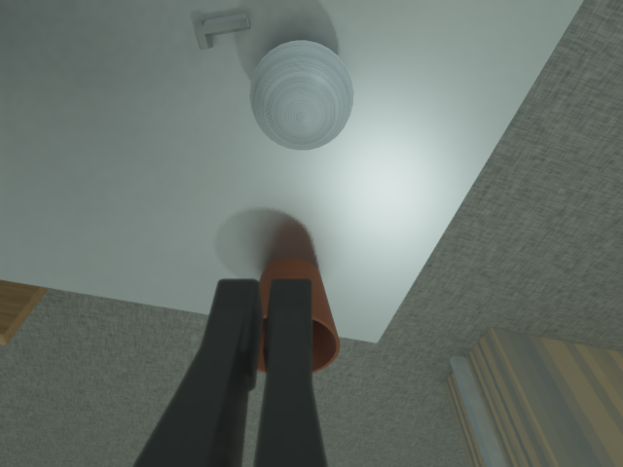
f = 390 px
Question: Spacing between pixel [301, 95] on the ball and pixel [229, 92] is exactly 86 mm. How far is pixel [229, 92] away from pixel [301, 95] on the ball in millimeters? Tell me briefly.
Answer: No need to estimate: it's 86 mm.

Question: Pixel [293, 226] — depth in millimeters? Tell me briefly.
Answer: Depth: 353 mm.

